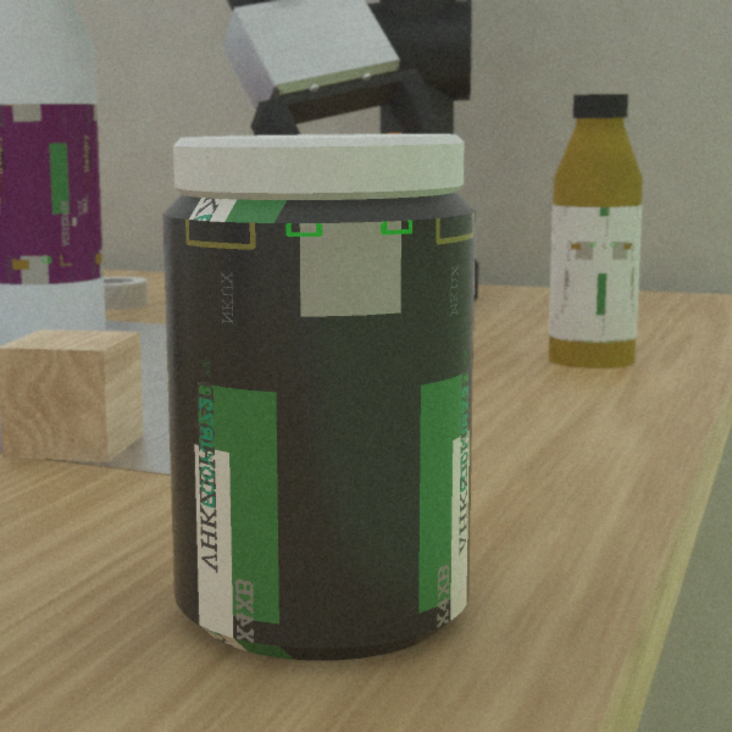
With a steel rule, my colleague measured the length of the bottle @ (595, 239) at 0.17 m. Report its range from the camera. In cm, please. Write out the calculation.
Physical size = 17.0 cm (as stated)
Edge pixels: (591, 368), (600, 95)
Size in pixels = √((600 − 591)² + (368 − 95)²) = 273 px
Focal length ≈ 1260 px
Distance from the camera = focal length × physical size / size in pixels = 1260 × 17.0 / 273 = 78.5 cm
